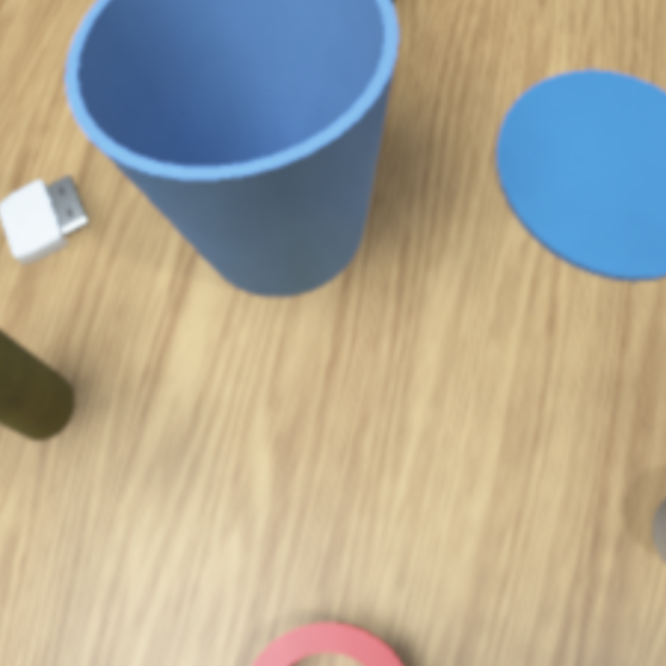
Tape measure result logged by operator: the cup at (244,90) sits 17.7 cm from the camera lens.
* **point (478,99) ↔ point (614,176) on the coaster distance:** 4 cm
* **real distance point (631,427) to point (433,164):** 8 cm
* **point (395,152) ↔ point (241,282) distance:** 5.4 cm
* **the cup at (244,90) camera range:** 17.7 cm
